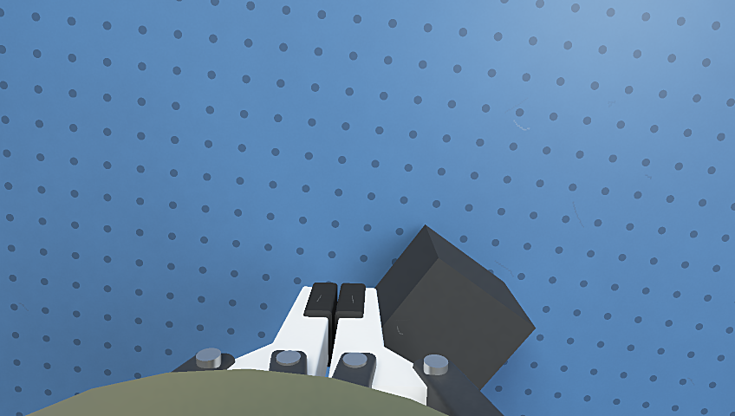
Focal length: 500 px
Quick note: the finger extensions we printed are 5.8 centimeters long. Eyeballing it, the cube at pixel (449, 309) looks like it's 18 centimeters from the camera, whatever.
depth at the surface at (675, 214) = 18.1 centimeters
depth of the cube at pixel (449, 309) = 15 centimeters
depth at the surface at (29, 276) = 18.9 centimeters
